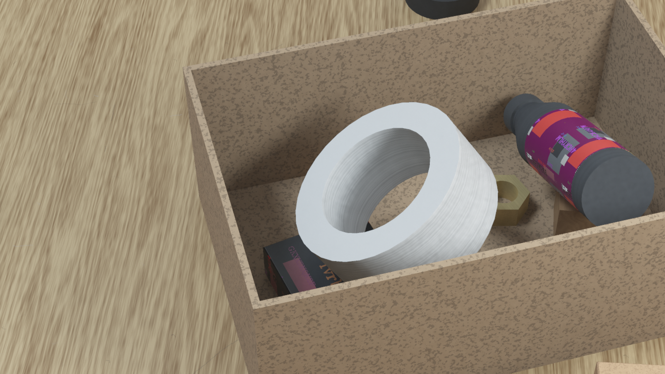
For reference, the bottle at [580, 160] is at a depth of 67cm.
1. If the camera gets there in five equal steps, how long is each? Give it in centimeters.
13.4
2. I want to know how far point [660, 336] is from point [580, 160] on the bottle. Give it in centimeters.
11.5
